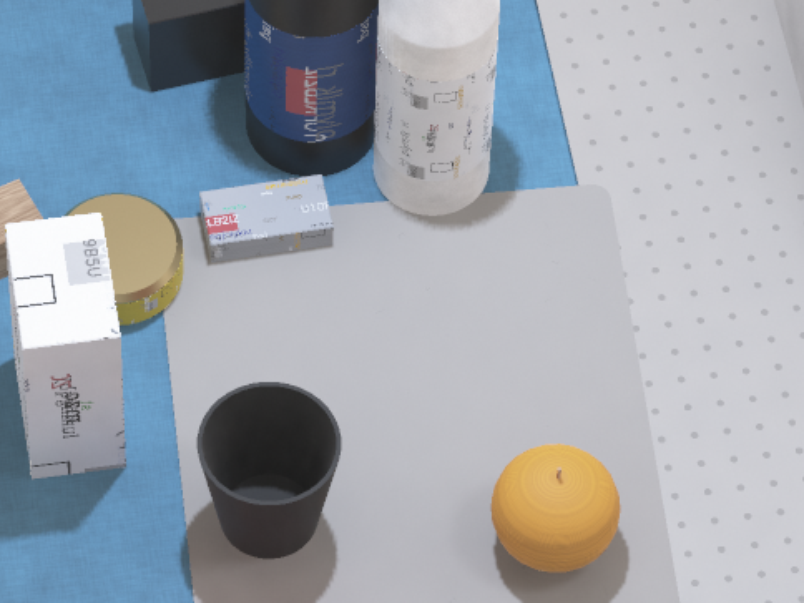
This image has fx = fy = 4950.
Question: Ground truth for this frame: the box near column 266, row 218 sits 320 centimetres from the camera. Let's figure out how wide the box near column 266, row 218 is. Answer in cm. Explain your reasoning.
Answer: Distance ~ 320.0 cm, as given
Opposite edges: (261, 182), (271, 253)
Size in the image = sqrt((271 - 261)**2 + (253 - 182)**2) = 72 px
Real size = distance * size in the image / focal length = 320.0 * 72 / 4950 = 4.7 cm
